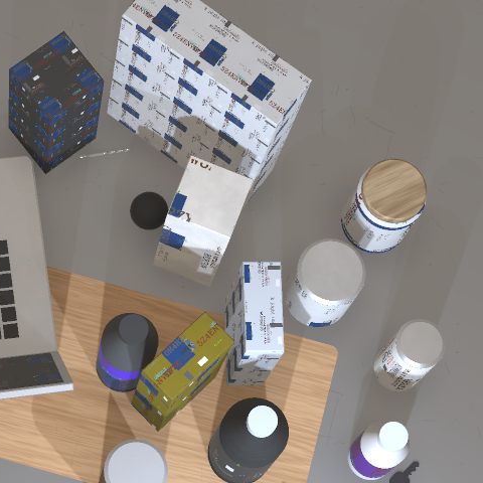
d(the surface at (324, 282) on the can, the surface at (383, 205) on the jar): 0.1 meters.
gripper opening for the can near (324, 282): 0.07 meters.
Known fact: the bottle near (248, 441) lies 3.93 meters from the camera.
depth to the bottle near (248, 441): 3.93 meters.
